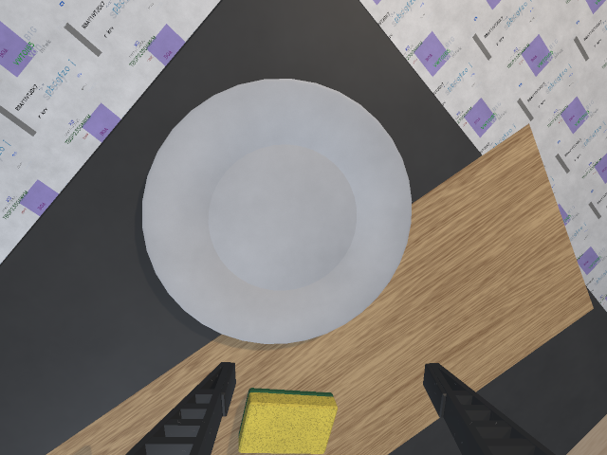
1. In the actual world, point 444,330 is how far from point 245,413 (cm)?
26.3 cm
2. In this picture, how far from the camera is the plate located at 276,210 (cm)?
31.9 cm
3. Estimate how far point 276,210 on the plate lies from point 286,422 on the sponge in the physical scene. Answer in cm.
24.2 cm
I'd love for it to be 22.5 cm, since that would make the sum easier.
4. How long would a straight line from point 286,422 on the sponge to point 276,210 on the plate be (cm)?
24.2 cm
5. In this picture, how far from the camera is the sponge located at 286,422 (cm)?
35.9 cm
